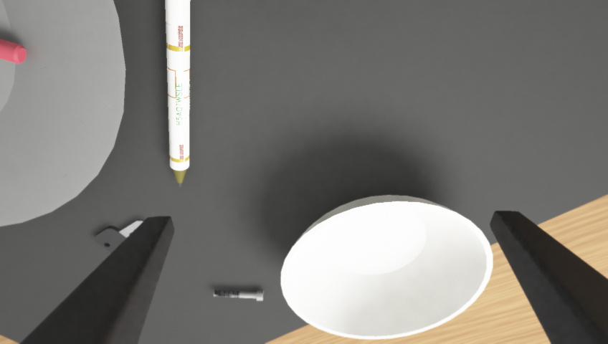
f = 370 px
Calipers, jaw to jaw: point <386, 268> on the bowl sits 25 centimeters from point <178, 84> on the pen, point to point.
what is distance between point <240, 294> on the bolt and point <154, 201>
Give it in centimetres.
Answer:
13.3
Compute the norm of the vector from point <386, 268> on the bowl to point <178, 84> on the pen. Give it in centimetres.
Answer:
25
